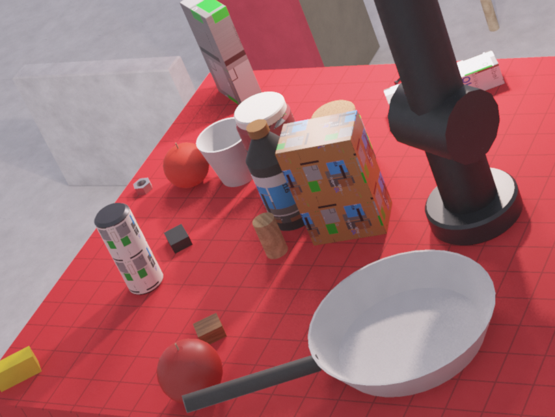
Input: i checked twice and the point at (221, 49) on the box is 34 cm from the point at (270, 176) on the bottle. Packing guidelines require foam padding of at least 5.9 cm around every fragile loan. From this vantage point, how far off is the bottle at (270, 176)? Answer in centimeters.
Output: 190
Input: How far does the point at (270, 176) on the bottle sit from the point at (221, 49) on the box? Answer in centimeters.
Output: 34
